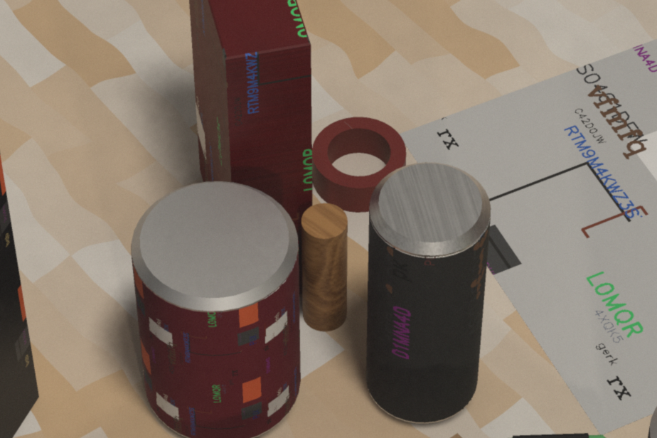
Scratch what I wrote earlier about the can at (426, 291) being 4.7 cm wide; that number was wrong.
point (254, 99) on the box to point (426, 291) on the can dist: 11.4 cm
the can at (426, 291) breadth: 5.2 cm
